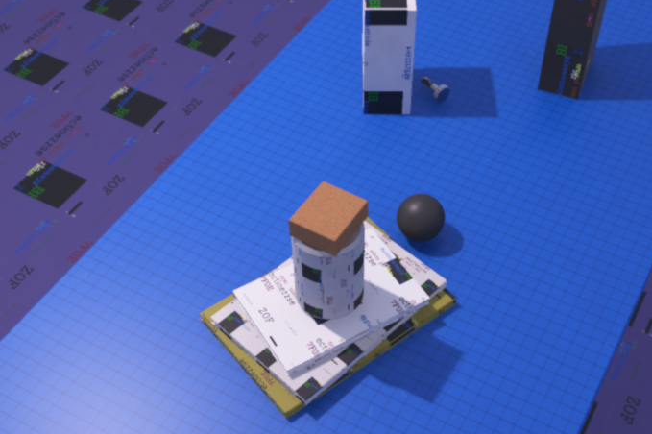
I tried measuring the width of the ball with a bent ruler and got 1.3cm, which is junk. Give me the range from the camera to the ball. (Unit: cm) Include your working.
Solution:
Actual span ≈ 5.5 cm
Endpoints: (403, 234), (437, 200)
Span in the image = √((437 - 403)² + (234 - 200)²) = 48 px
Focal length ≈ 960 px
Distance from the camera = focal length · actual span / span in the image = 960 · 5.5 / 48 = 110.0 cm
